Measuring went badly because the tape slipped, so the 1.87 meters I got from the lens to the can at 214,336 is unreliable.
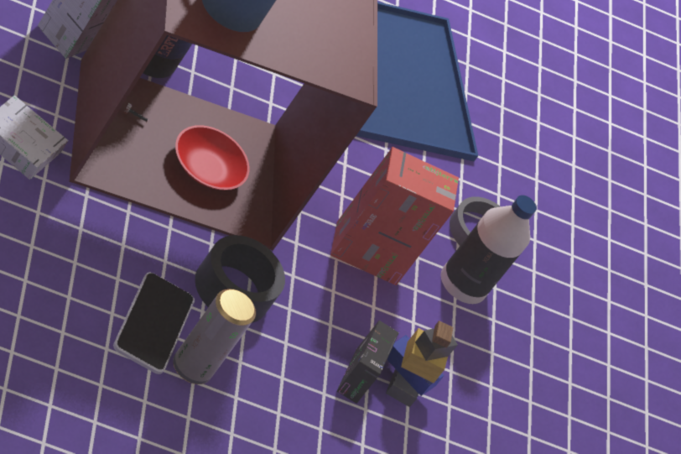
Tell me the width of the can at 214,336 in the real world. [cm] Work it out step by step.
Distance from the camera ≈ 375.0 cm
Edges: (196, 324), (231, 349)
Apparent size = √((231 − 196)² + (349 − 324)²) = 43 px
Focal length ≈ 3100 px
True size = distance from the camera × apparent size / focal length = 375.0 × 43 / 3100 = 5.2 cm
